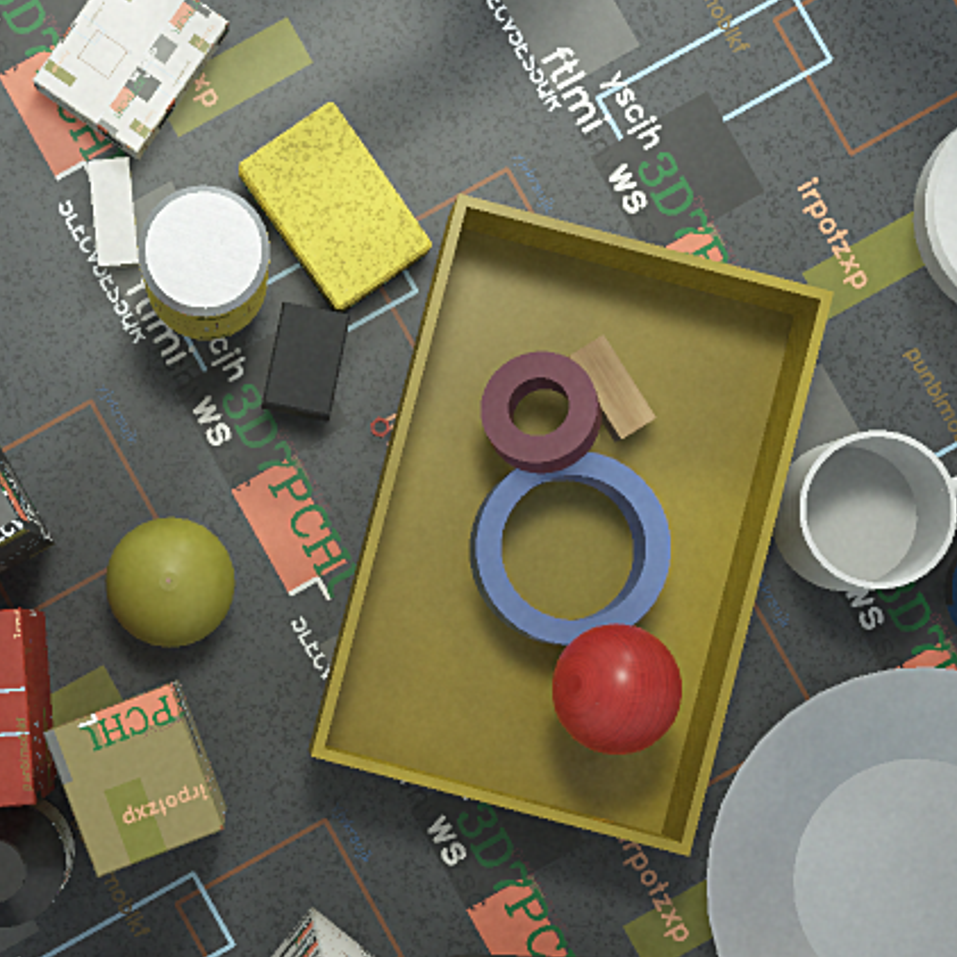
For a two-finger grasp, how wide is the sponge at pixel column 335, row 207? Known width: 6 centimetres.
6 centimetres.
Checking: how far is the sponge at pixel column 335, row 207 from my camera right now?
About 143 centimetres.
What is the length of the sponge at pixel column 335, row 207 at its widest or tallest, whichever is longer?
About 9 centimetres.
